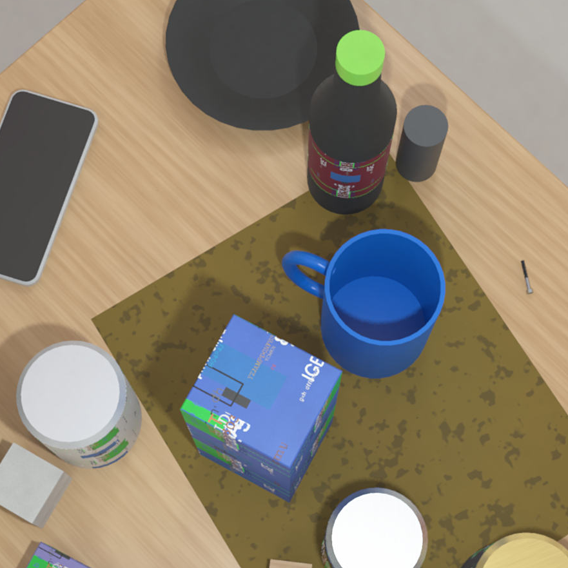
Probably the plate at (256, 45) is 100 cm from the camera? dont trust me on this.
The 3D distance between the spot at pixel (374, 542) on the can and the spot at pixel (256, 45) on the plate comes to 42.8 cm.
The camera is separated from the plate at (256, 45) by 108.7 cm.
